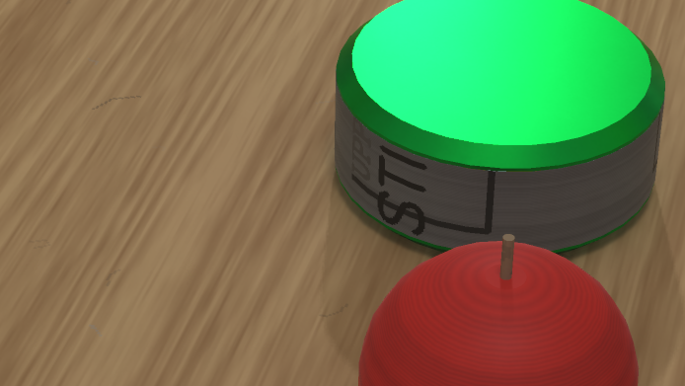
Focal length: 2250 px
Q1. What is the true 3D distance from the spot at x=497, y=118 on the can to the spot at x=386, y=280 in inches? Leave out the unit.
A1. 1.9

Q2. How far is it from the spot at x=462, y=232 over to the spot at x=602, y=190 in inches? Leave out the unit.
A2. 1.4

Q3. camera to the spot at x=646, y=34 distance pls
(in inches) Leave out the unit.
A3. 25.8

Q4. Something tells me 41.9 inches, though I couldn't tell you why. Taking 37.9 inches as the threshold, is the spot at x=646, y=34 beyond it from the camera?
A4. no

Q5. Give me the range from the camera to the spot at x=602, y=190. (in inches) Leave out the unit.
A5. 21.9

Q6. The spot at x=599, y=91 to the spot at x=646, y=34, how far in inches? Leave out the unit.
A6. 3.8

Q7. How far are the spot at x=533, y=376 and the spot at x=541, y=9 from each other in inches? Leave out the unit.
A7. 6.6

